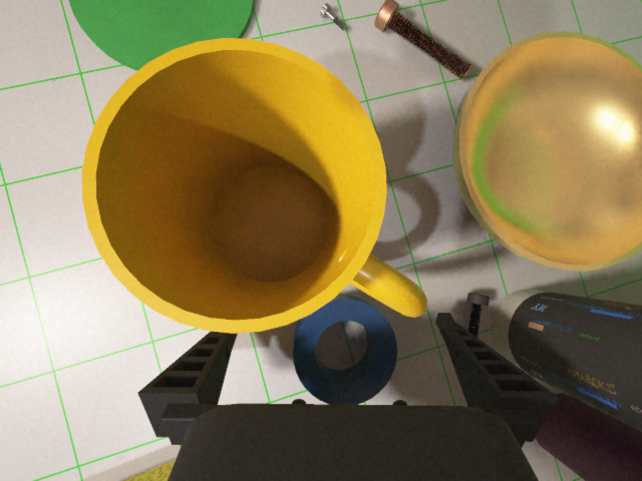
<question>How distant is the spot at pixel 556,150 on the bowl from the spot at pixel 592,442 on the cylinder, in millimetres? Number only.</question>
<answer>161</answer>
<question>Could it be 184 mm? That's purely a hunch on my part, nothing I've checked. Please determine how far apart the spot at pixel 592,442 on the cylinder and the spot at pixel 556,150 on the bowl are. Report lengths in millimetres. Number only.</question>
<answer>161</answer>
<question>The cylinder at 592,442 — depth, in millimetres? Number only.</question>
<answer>147</answer>
